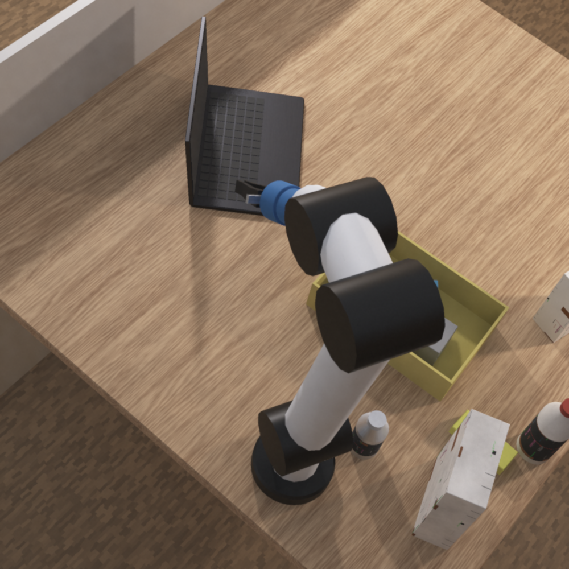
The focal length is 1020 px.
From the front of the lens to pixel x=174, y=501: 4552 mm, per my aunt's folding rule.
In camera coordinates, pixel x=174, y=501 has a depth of 4552 mm.
